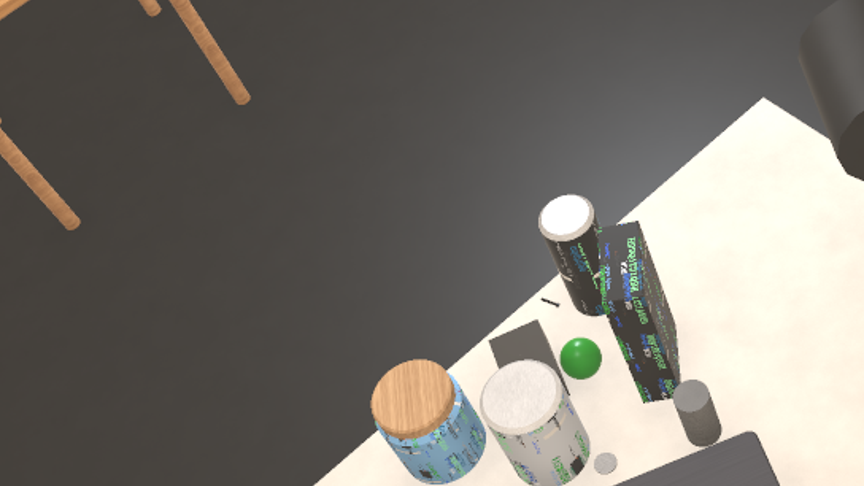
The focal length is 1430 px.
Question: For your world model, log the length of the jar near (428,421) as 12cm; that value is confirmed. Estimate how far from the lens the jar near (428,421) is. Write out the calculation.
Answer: Real size = 12.0 cm (as stated)
Edge pixels: (393, 369), (463, 474)
Size in pixels = sqrt((463 - 393)**2 + (474 - 369)**2) = 126 px
Depth = focal length * real size / size in pixels = 1430 * 12.0 / 126 = 136.2 cm
